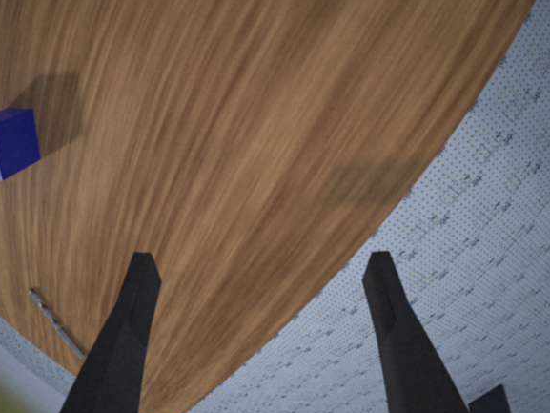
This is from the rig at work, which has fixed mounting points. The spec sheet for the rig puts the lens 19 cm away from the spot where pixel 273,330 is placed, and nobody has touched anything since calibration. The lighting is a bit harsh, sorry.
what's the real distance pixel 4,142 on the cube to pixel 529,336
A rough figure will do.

208 cm

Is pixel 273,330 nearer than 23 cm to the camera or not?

yes

